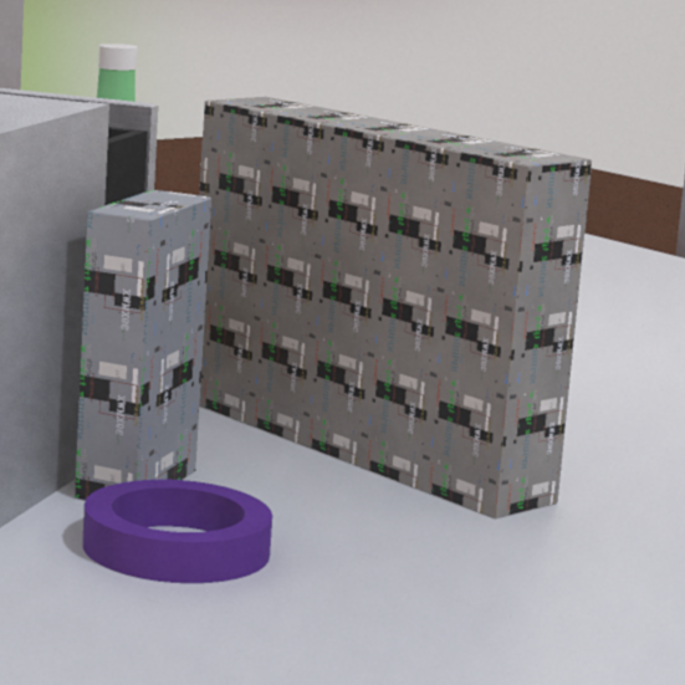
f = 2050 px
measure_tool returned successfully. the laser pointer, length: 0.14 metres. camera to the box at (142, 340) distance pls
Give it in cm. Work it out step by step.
True size ≈ 17.4 cm
Endpoints: (137, 480), (150, 192)
Size in pixels = √((150 − 137)² + (480 − 192)²) = 288 px
Depth = focal length × true size / size in pixels = 2050 × 17.4 / 288 = 123.9 cm
